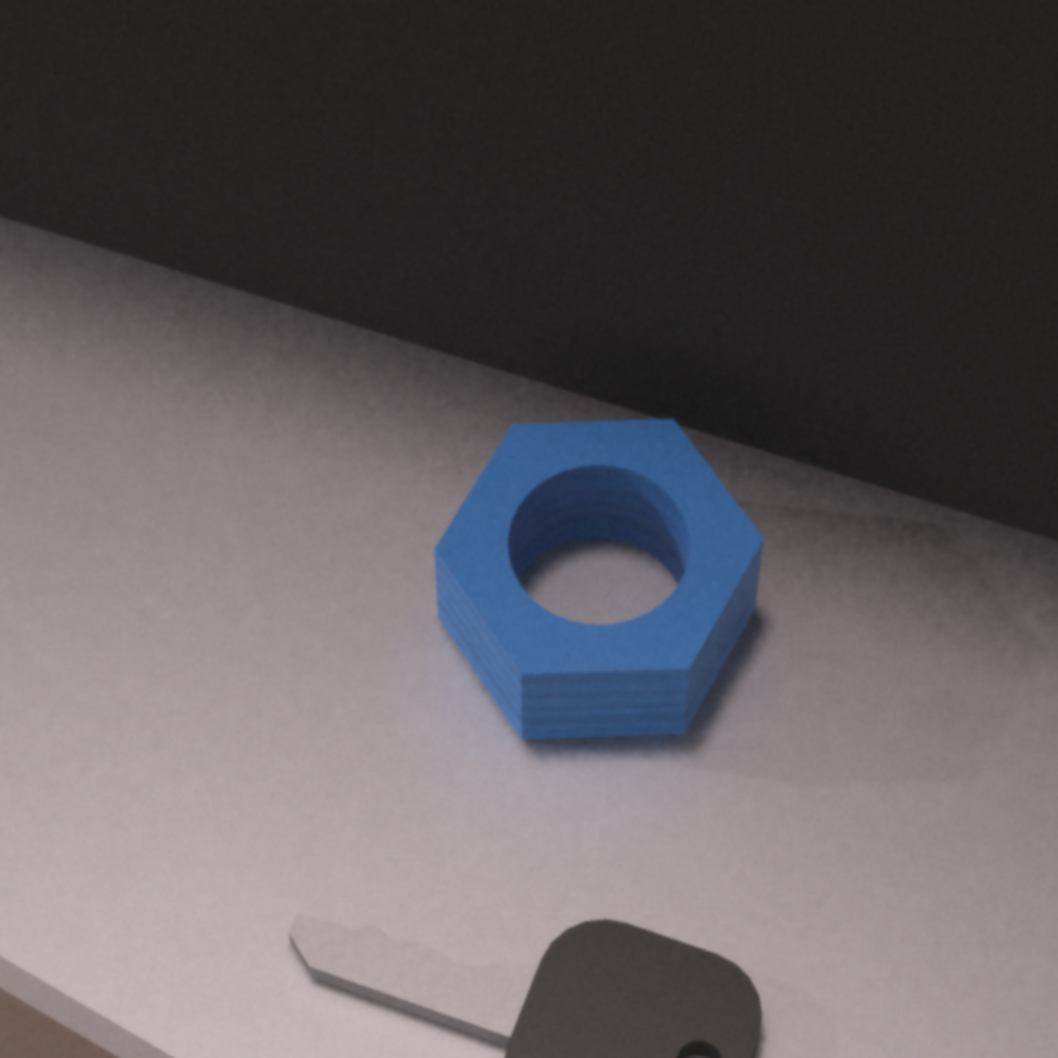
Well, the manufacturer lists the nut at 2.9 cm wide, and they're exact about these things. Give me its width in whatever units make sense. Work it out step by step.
Actual size = 2.9 cm, as given
Answer: 2.9 cm
